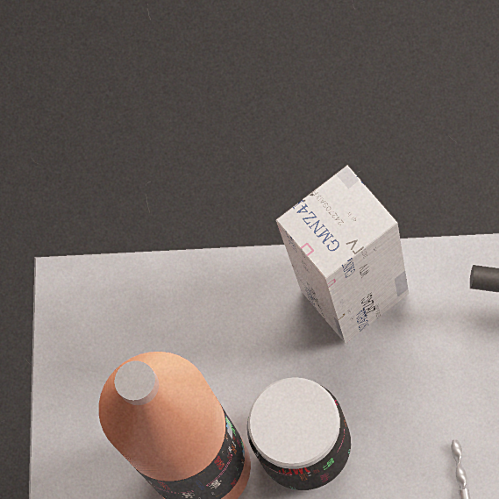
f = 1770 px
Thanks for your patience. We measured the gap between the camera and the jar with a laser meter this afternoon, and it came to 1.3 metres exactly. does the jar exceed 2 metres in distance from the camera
No
